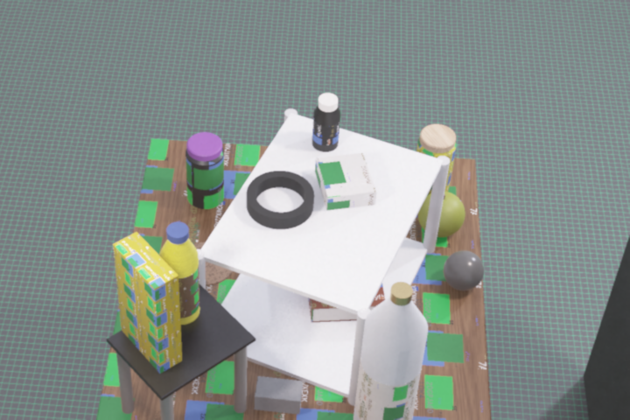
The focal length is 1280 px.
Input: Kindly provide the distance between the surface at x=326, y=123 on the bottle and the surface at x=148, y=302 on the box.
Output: 0.48 m
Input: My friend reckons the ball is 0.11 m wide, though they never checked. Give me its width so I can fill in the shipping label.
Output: 0.06 m
